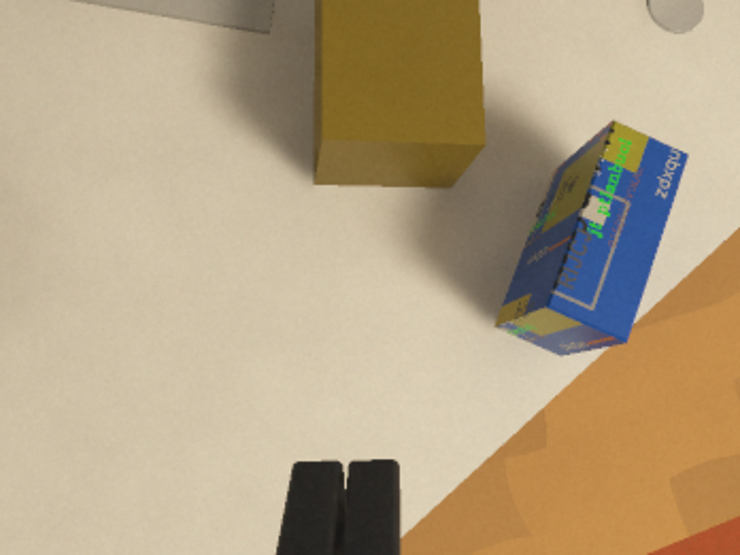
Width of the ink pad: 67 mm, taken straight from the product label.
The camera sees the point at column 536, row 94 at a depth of 290 mm.
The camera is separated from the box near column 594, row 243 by 224 mm.
